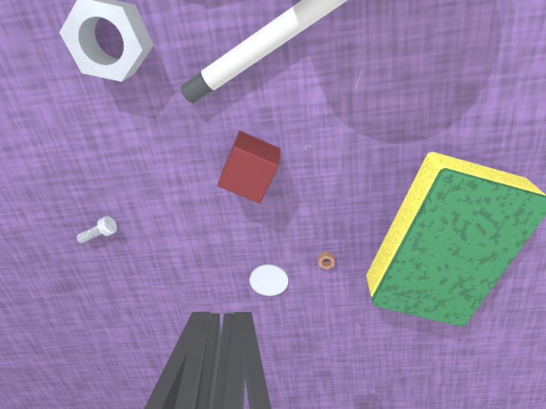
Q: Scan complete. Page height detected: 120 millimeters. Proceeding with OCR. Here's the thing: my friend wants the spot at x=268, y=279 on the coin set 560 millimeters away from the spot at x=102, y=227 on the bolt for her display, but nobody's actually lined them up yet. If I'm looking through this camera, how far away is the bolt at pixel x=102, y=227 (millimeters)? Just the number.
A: 234
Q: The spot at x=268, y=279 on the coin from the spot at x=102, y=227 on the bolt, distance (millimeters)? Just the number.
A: 108
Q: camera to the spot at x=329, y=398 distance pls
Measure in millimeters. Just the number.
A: 323
